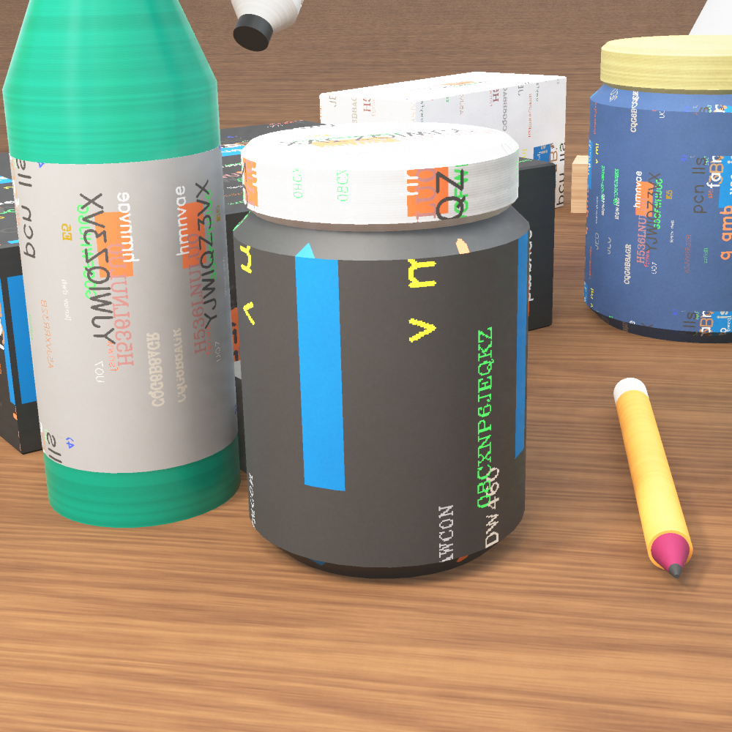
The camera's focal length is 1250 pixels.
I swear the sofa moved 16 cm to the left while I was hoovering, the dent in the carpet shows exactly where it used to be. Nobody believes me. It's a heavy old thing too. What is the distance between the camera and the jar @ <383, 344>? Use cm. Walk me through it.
Real size ≈ 6.6 cm
Edge pixels: (240, 350), (527, 350)
Size in the image = 527 - 240 = 287 px
Distance = focal length * real size / size in the image = 1250 * 6.6 / 287 = 28.7 cm
